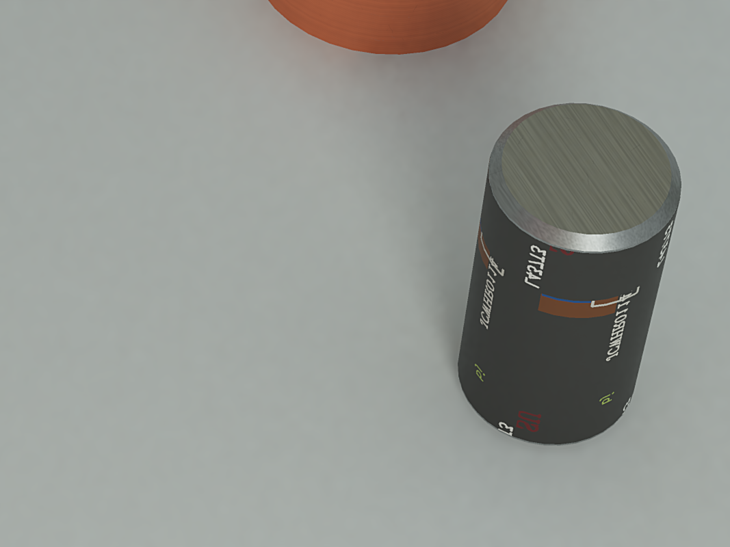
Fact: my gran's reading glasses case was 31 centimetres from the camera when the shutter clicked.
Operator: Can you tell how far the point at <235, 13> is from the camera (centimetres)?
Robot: 117.4 centimetres
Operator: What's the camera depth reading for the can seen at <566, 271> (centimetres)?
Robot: 96.7 centimetres
